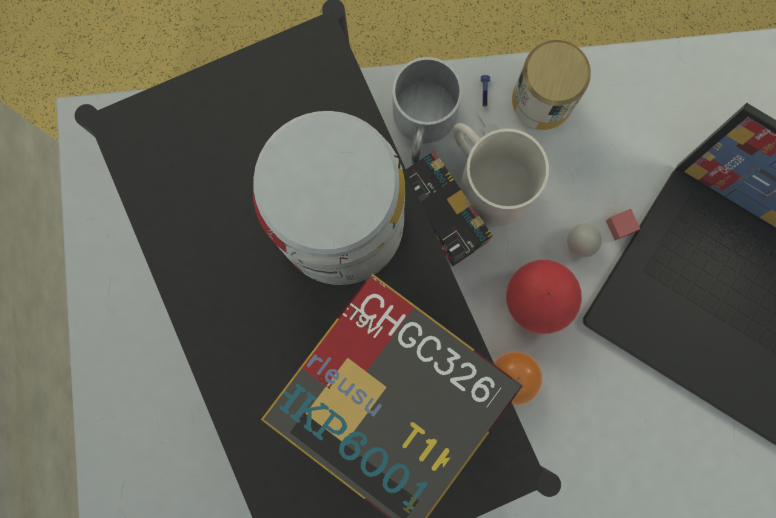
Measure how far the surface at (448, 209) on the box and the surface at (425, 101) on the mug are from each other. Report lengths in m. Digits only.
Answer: 0.154
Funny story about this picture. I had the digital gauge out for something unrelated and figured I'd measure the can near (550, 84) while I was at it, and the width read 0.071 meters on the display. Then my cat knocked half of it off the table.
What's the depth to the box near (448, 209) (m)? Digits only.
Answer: 1.074
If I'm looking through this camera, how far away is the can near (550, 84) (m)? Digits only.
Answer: 1.04
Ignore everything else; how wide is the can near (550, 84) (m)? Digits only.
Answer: 0.071
